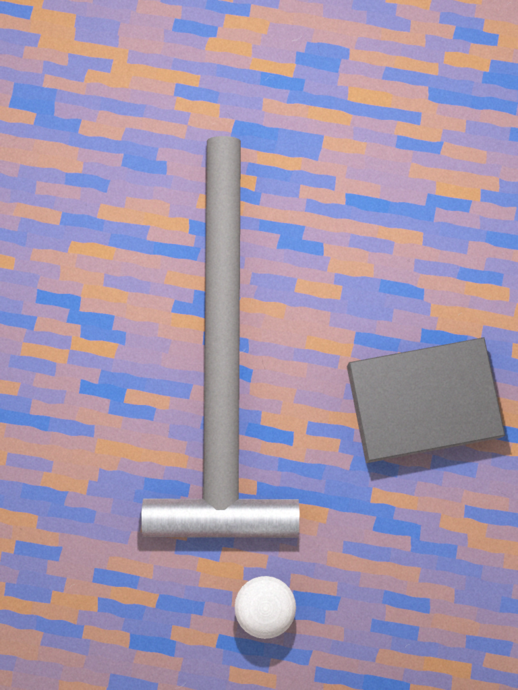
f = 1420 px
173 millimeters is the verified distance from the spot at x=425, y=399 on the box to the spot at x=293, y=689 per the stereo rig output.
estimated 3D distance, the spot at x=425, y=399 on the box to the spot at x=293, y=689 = 173 millimeters
